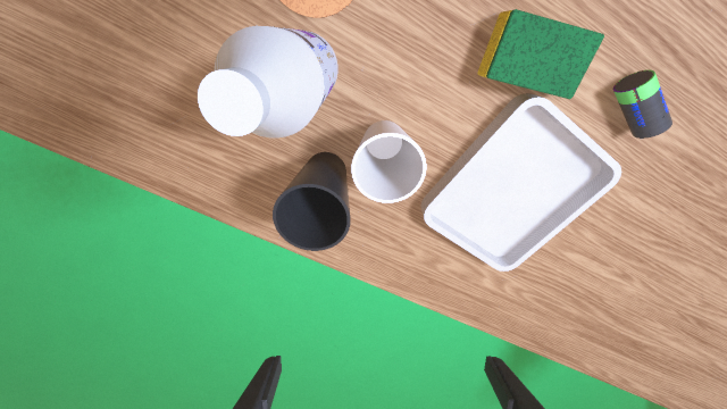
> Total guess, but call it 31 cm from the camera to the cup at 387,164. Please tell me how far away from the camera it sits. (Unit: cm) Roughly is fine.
35
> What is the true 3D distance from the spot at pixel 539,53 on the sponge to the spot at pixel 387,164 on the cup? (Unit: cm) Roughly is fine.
18
